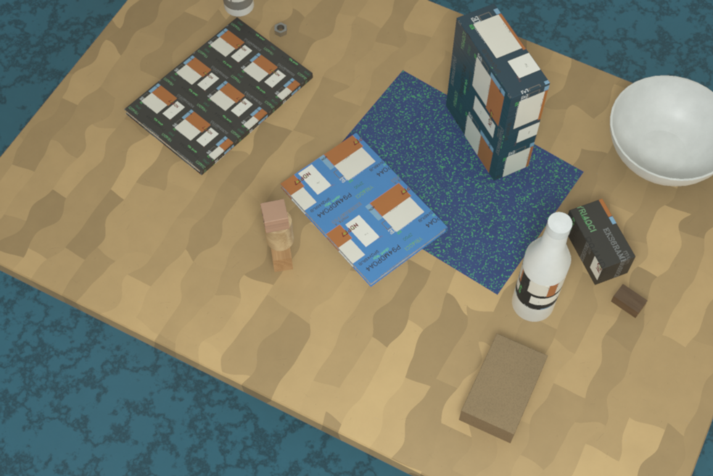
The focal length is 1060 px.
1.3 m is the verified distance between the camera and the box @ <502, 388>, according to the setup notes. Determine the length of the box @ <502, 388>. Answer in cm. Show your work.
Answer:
Depth = 130.0 cm (as stated)
Opposite edges: (484, 431), (521, 344)
Size in pixels = sqrt((521 - 484)**2 + (431 - 344)**2) = 95 px
Physical size = depth * size in pixels / focal length = 130.0 * 95 / 1060 = 11.7 cm
